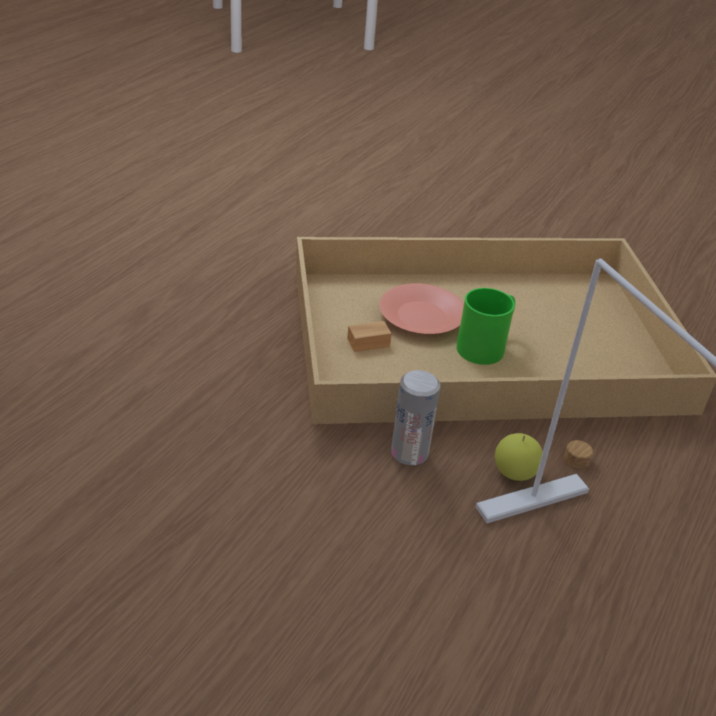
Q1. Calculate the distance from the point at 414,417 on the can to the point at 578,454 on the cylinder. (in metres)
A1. 0.249 metres

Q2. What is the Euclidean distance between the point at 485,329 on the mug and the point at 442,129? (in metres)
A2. 0.917 metres

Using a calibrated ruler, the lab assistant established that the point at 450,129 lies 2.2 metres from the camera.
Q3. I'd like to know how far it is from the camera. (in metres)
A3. 2.2 metres

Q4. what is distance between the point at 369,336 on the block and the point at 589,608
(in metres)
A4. 0.562 metres

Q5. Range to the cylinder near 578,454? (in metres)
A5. 1.279 metres

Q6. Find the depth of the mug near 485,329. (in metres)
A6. 1.418 metres

